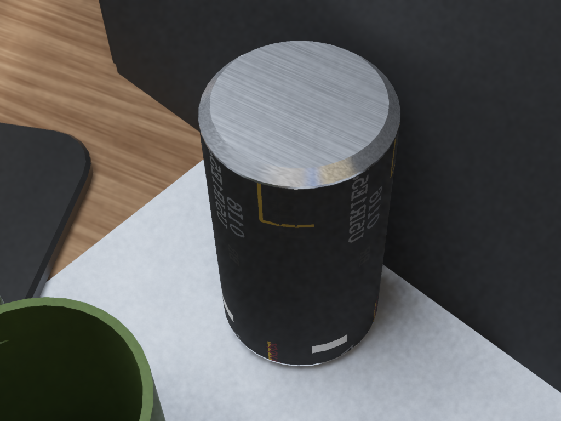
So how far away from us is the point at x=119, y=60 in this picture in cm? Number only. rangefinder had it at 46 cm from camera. 46
